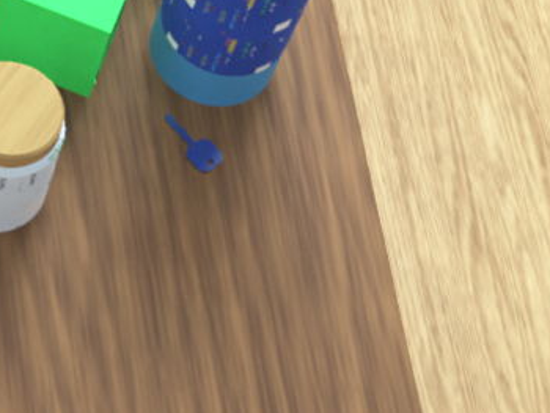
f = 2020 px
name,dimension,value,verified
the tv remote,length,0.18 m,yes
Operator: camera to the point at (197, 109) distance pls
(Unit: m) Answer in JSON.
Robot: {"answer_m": 1.35}
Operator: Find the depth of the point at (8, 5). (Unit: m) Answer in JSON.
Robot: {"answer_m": 1.27}
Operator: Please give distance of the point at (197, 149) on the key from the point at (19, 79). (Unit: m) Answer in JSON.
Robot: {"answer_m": 0.16}
